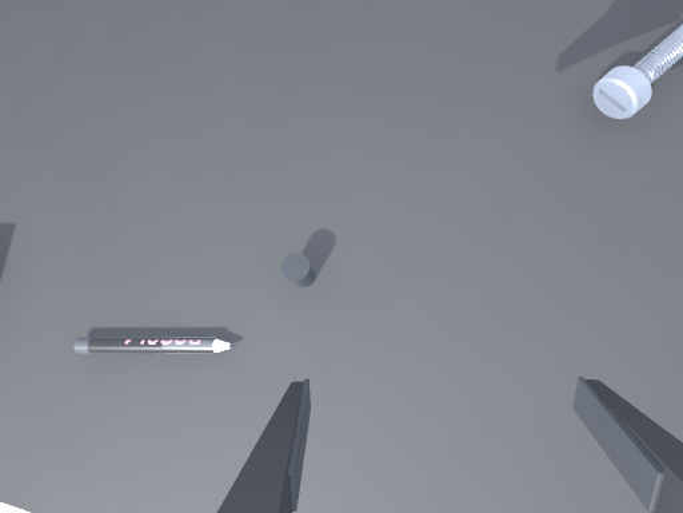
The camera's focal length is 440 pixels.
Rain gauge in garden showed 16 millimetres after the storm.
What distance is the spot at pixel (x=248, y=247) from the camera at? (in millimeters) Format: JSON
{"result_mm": 376}
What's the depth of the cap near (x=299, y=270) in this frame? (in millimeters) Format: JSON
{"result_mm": 335}
